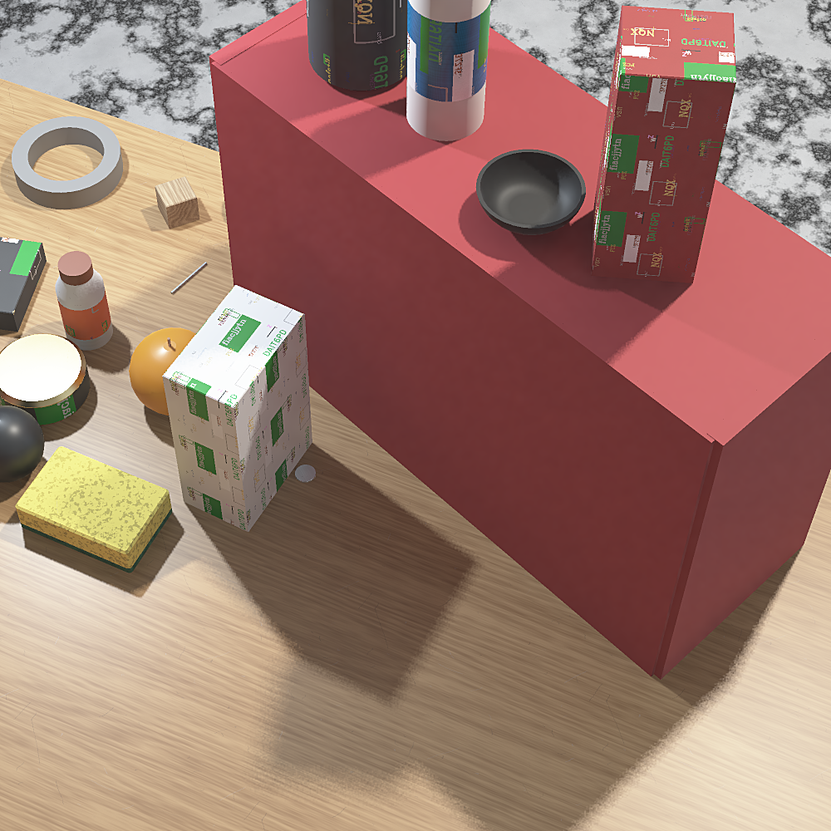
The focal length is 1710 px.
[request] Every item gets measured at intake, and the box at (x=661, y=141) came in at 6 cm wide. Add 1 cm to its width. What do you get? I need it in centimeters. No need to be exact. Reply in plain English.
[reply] That would be 7 cm.
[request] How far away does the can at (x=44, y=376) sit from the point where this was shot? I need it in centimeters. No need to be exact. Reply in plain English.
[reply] It's 116 cm away.
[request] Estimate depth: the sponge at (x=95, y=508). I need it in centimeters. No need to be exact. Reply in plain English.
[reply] Depth: 109 cm.
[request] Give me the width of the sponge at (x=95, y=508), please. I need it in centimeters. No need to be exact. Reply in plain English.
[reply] 6 cm
